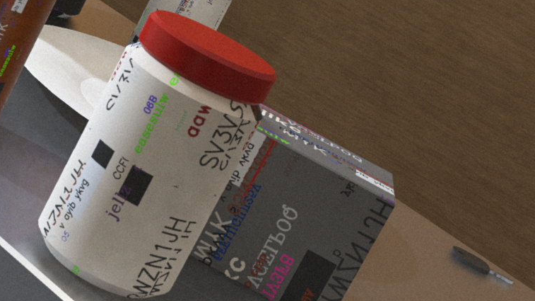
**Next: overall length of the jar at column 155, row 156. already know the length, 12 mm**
About 12.2 cm, going by the photo. Is 12 mm a typo?

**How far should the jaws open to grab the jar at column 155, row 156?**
6.5 cm or so.

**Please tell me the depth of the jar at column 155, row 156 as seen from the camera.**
53.9 cm or so.

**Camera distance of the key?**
91.2 cm from the camera.

